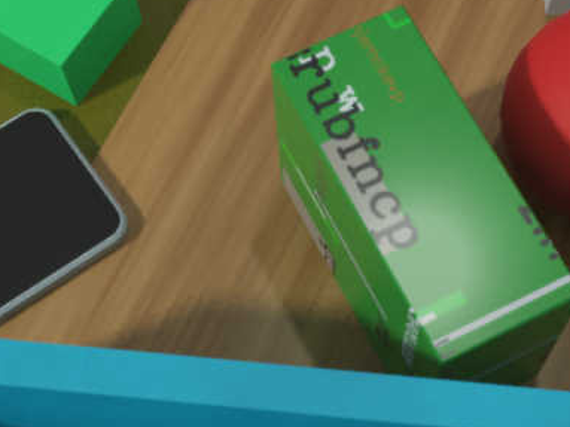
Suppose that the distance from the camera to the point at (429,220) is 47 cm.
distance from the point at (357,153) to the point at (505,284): 8 cm
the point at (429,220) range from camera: 47 cm
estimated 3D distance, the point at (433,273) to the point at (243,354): 14 cm
